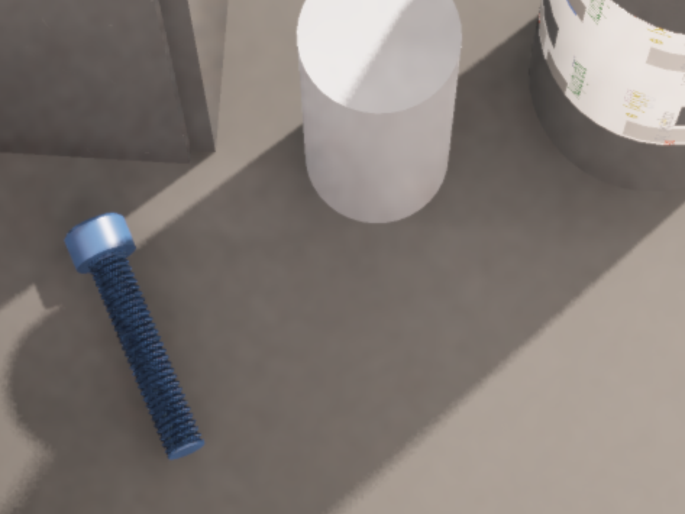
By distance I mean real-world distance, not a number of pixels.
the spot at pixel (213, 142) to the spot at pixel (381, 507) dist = 0.098 m
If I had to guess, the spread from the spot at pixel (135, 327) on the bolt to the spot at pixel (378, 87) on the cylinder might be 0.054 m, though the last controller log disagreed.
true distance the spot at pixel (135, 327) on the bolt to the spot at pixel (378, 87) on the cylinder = 0.103 m
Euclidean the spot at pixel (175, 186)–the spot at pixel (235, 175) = 0.015 m
